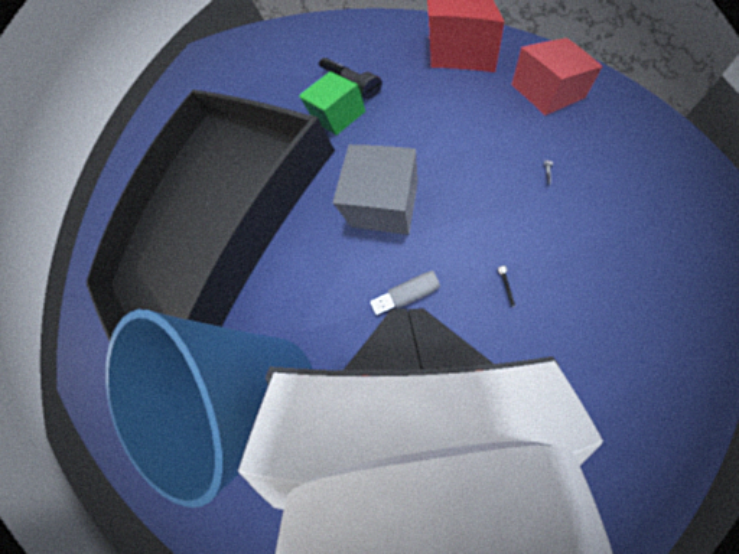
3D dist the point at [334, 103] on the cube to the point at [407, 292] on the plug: 140 millimetres
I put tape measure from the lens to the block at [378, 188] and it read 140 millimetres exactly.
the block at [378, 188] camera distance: 140 millimetres
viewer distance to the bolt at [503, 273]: 154 millimetres
